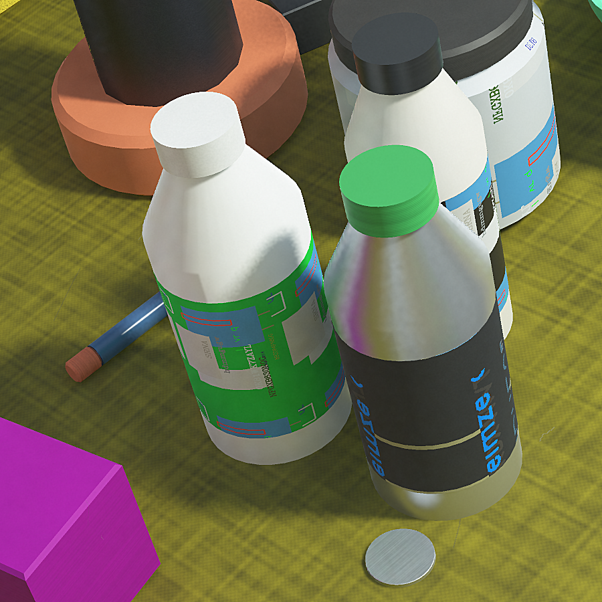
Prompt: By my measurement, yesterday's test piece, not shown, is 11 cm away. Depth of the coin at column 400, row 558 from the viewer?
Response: ~63 cm.

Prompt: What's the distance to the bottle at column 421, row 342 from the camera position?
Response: ~58 cm.

